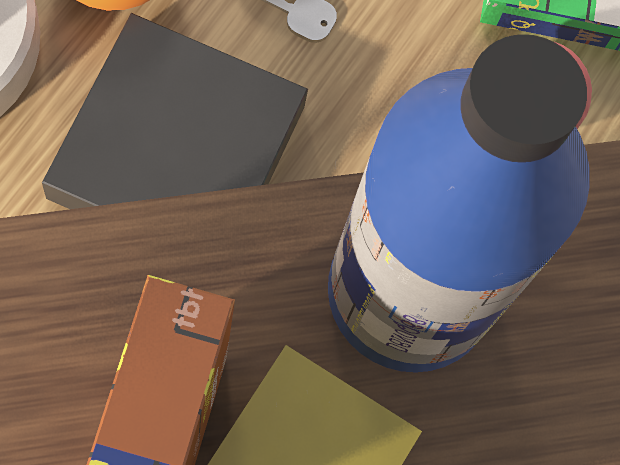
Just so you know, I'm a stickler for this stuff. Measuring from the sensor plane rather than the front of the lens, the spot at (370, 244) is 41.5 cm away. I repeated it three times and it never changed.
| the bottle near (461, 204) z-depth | 36.7 cm |
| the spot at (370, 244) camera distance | 41.5 cm |
